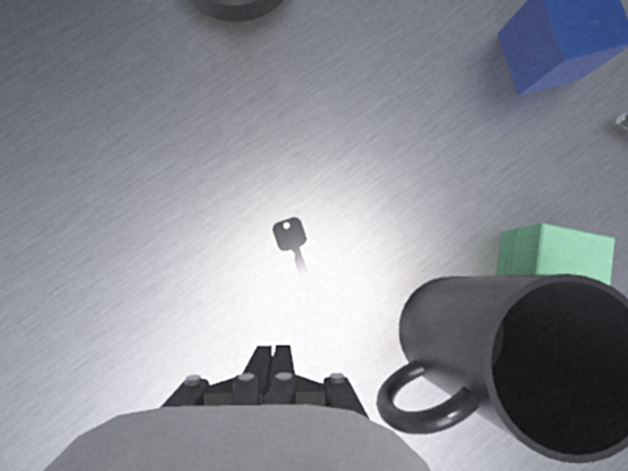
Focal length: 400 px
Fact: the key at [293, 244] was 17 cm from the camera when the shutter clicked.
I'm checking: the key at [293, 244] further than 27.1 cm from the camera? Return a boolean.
False
